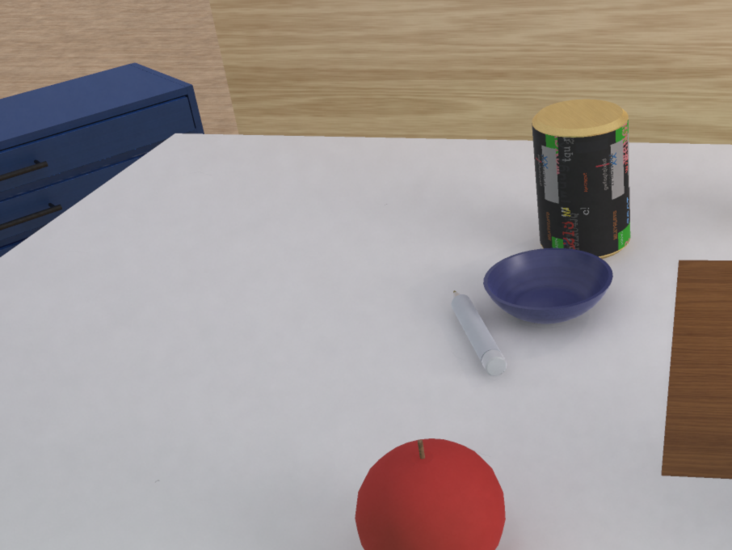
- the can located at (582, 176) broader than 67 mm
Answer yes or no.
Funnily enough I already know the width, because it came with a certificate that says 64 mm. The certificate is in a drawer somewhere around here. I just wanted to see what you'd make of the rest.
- No
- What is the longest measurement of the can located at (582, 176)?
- 104 mm
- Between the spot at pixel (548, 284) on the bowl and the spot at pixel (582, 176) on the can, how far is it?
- 76 mm
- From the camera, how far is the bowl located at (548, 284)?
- 708 mm
